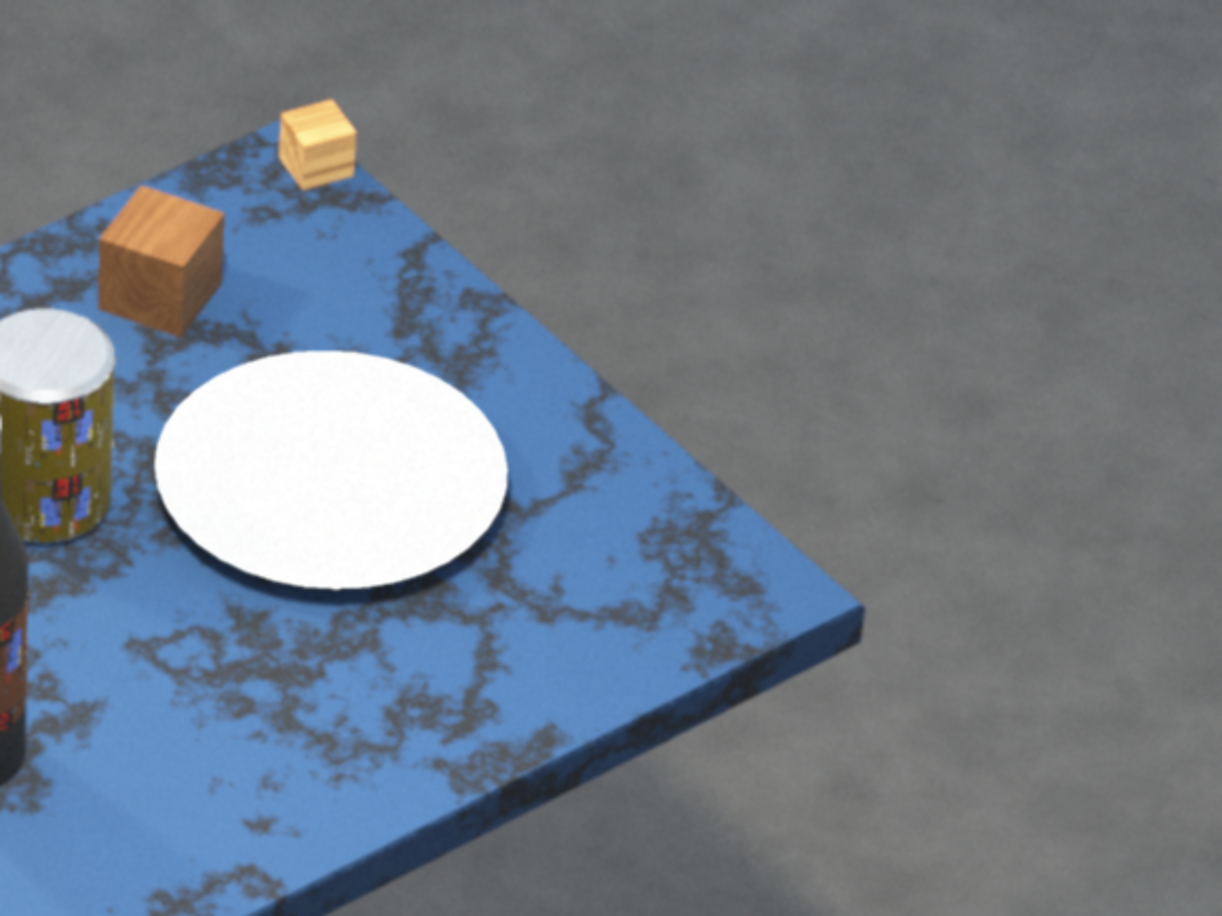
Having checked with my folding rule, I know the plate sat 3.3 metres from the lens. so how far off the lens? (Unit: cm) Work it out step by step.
Distance = 330.0 cm (given)
There's nothing to calculate: the depth is 330.0 cm.
